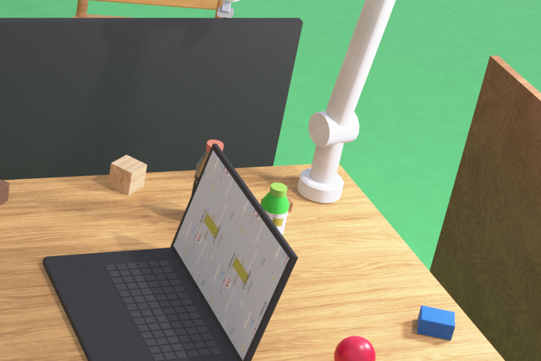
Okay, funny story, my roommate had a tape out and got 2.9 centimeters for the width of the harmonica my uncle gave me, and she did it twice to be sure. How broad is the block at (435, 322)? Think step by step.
Distance from the camera ≈ 240.9 cm
Endpoints: (417, 318), (455, 326)
Span in pixels = √((455 − 417)² + (326 − 318)²) = 39 px
Focal length ≈ 1430 px
Actual span = distance from the camera × span in pixels / focal length = 240.9 × 39 / 1430 = 6.6 cm
